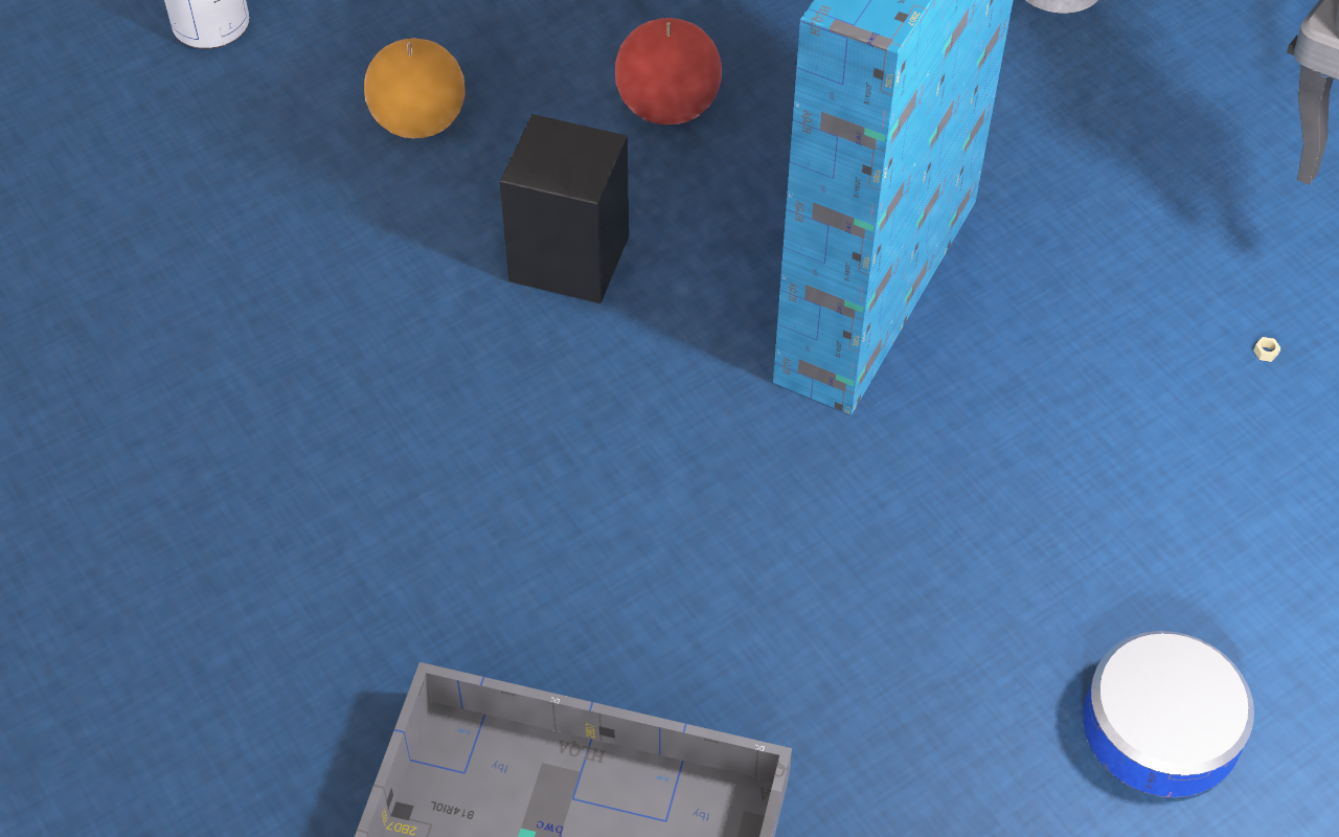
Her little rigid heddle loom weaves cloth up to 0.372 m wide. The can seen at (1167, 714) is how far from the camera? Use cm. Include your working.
Physical size ≈ 8.3 cm
Edges: (1093, 677), (1241, 751)
Size in pixels = sqrt((1241 - 1093)^2 + (751 - 677)^2) = 165 px
Focal length ≈ 2060 px
Depth = focal length * physical size / size in pixels = 2060 * 8.3 / 165 = 103.6 cm
